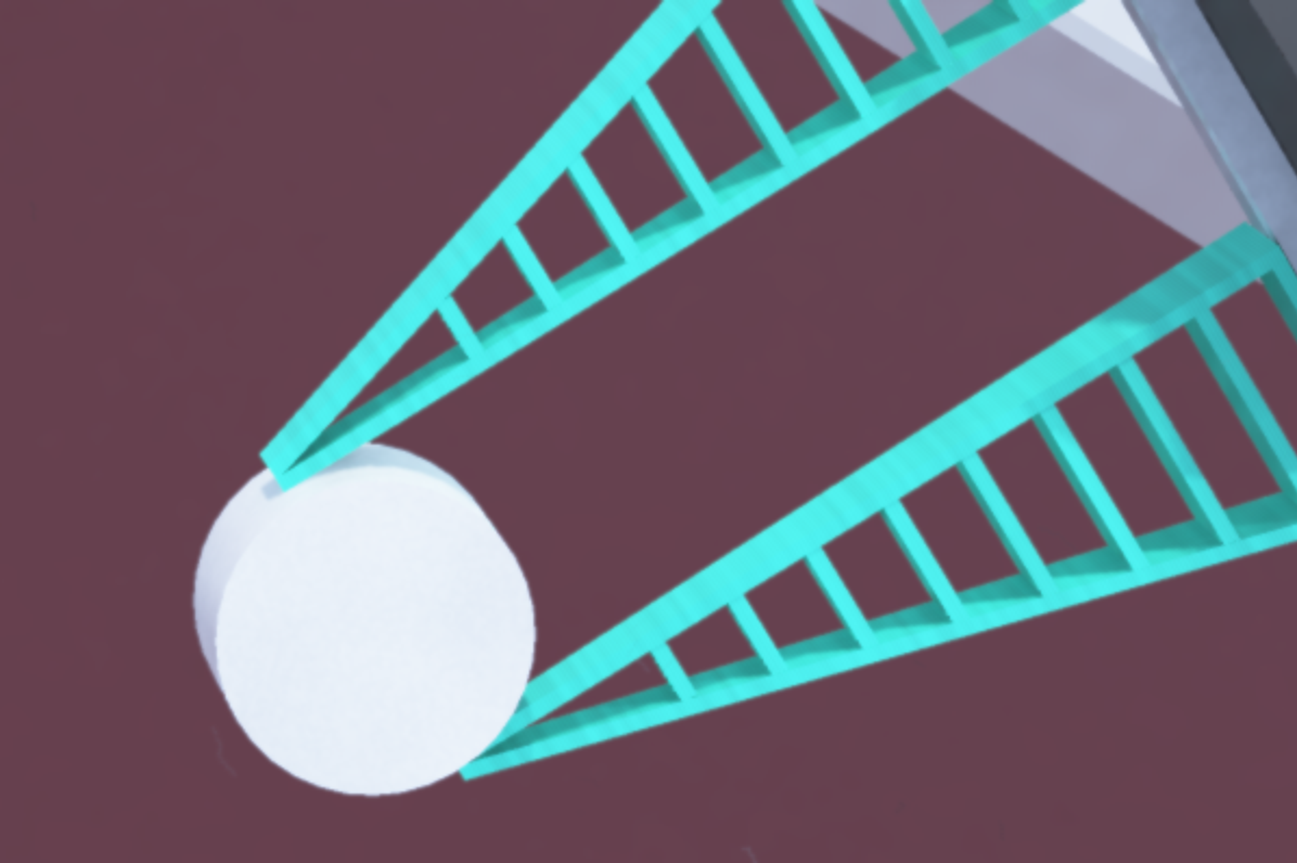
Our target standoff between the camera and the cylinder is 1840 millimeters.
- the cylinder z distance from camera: 879 millimeters
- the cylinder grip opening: 32 millimeters
